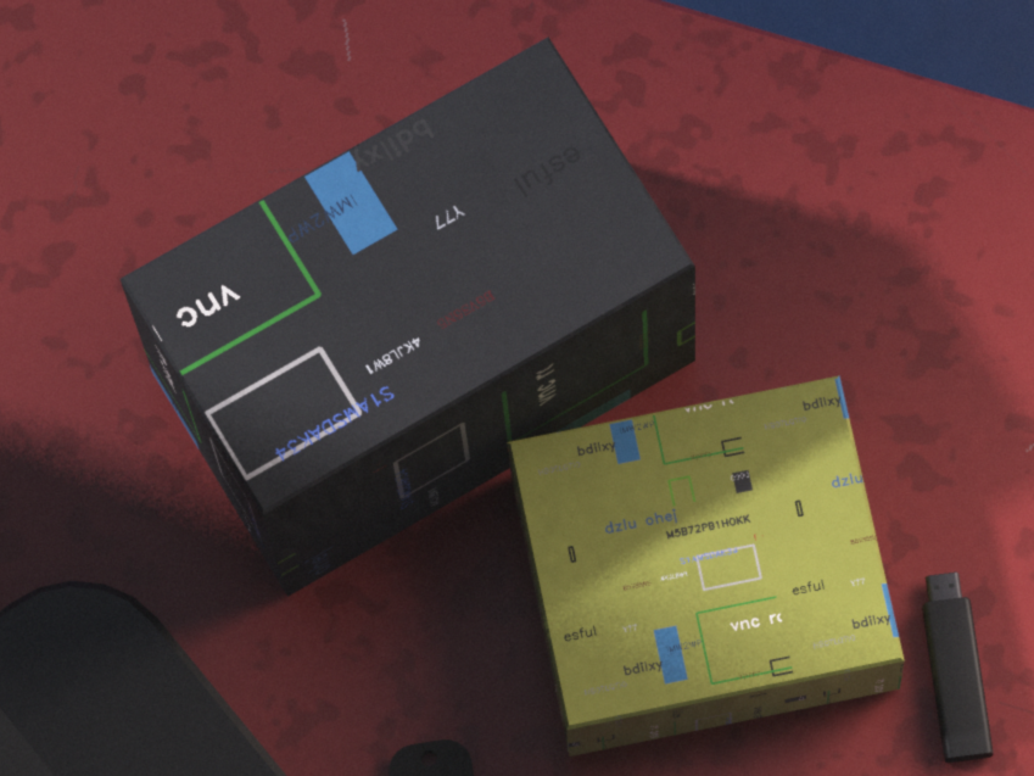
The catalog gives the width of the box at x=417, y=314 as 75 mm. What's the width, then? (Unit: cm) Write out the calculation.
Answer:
Real size ≈ 7.5 cm, as given
Answer: 7.5 cm
